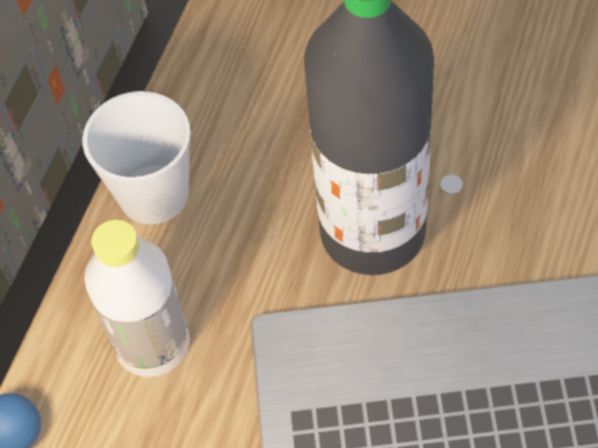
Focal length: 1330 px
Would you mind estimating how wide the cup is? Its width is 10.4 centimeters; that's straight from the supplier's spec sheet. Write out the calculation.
Real span = 10.4 cm (given)
So the width is 10.4 cm.
